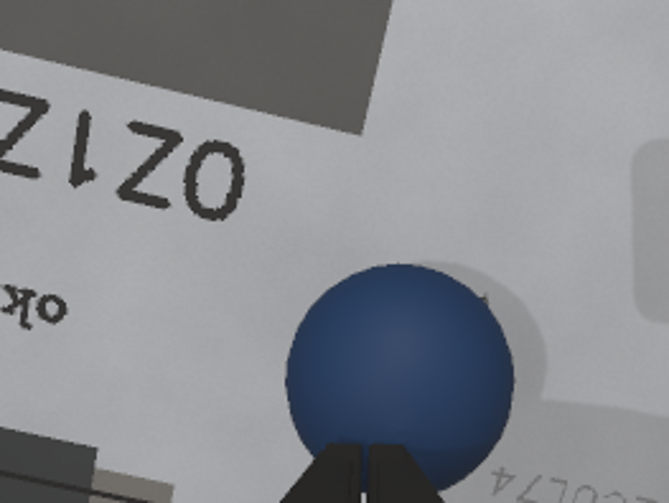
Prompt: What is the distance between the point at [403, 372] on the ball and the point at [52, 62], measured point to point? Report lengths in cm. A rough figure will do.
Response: 9 centimetres

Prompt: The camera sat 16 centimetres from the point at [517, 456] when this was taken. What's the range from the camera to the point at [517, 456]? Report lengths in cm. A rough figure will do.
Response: 16 centimetres

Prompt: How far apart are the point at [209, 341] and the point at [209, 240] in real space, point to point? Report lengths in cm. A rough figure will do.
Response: 2 centimetres

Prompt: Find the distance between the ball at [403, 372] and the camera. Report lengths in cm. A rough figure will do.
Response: 11 centimetres

